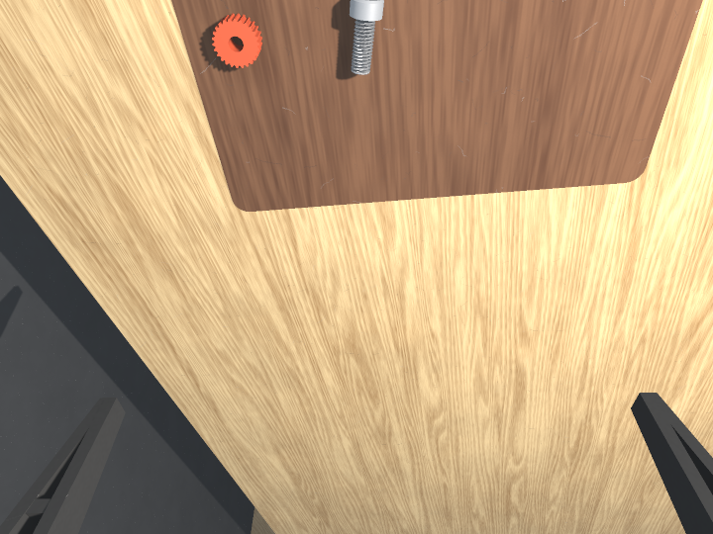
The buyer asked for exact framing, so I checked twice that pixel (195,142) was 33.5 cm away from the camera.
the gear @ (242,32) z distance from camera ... 27.7 cm.
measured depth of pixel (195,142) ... 33.5 cm.
